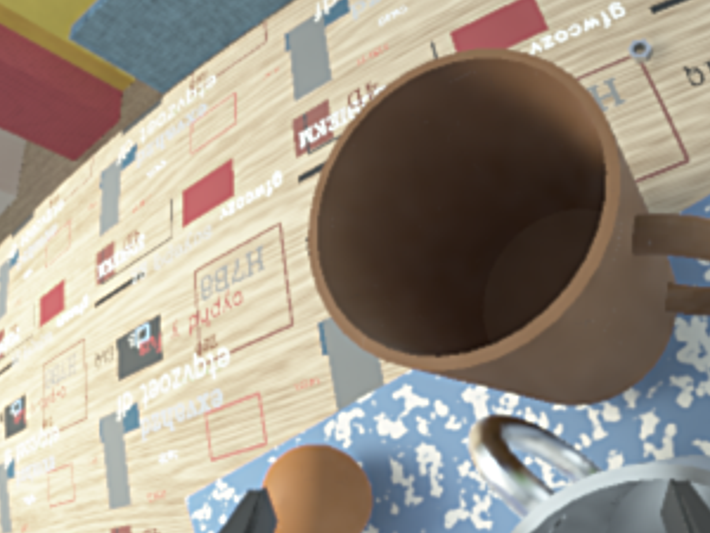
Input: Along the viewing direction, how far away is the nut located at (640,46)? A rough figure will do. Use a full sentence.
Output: The scene depth at the nut located at (640,46) is 9 inches.
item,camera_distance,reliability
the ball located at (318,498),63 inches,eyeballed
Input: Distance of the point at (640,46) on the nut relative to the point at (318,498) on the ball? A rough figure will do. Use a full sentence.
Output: Measured in 3D, the distance from the point at (318,498) on the ball to the point at (640,46) on the nut is 9 inches.
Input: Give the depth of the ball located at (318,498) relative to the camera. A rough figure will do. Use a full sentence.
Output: Seen from the camera, the ball located at (318,498) lies at a depth of 9 inches.
